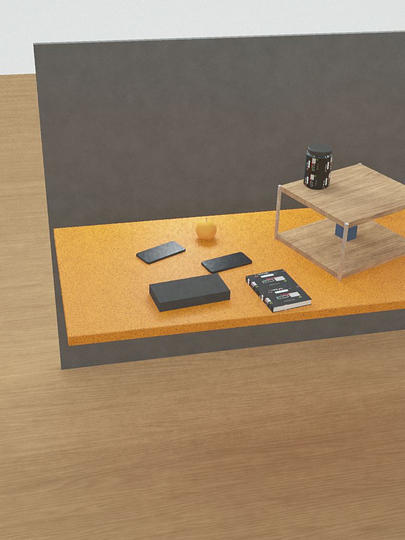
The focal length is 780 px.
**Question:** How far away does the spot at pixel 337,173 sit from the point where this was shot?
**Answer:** 249 cm.

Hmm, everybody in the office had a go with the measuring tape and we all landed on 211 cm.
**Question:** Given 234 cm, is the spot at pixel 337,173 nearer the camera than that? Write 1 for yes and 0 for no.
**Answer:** 1

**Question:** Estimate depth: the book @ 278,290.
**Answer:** 186 cm.

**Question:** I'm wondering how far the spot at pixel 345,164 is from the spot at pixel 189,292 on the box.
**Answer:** 89 cm.

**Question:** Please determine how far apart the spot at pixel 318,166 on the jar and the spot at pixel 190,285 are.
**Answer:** 46 cm.

